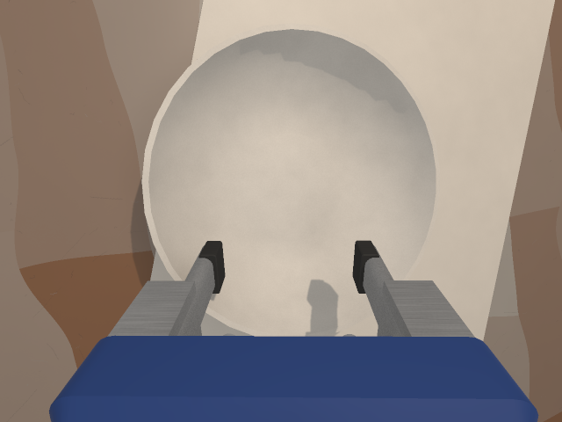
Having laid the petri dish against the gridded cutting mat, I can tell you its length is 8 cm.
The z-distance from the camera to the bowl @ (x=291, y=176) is 21 cm.
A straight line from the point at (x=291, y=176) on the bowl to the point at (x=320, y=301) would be 8 cm long.
